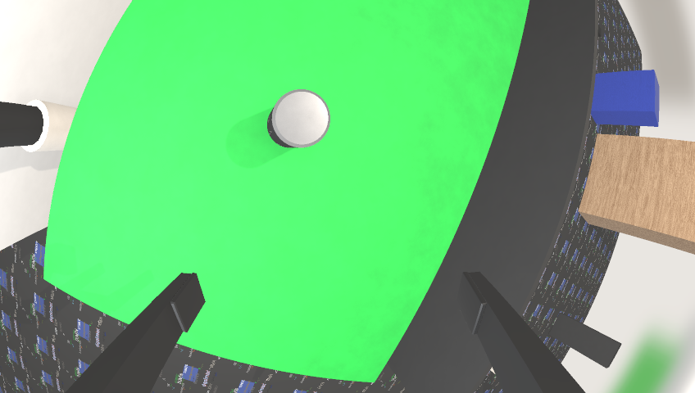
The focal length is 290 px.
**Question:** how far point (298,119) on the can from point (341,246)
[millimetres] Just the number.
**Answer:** 251

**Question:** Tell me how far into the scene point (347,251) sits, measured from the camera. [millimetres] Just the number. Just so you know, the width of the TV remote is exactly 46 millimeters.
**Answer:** 512

